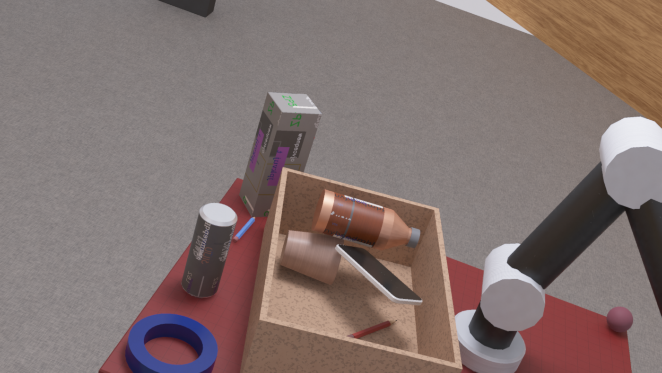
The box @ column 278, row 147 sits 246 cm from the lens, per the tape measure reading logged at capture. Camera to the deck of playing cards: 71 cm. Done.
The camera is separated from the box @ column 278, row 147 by 246 cm.
